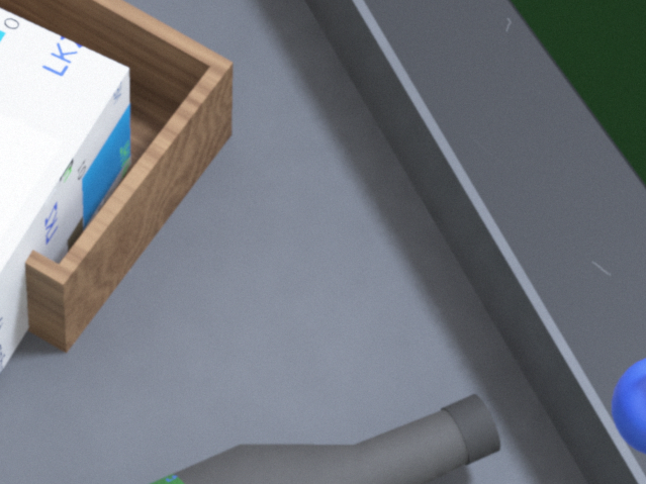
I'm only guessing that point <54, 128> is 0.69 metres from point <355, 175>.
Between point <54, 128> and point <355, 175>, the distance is 0.18 metres.
